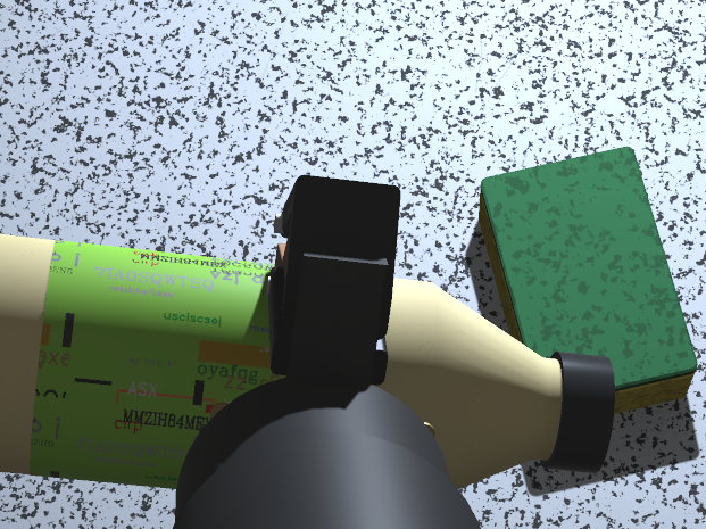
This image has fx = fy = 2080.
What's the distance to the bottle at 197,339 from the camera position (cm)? 49.1
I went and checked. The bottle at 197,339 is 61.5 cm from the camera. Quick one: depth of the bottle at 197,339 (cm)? 61.5
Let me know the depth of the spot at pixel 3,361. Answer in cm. 60.7
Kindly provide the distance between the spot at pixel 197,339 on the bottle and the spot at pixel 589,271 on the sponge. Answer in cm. 48.8
